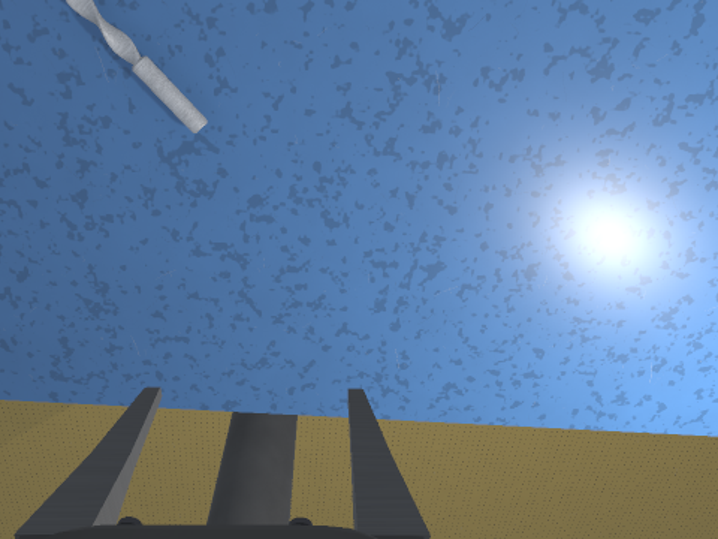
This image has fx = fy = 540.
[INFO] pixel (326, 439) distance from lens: 1.407 m
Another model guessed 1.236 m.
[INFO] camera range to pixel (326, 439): 1.407 m
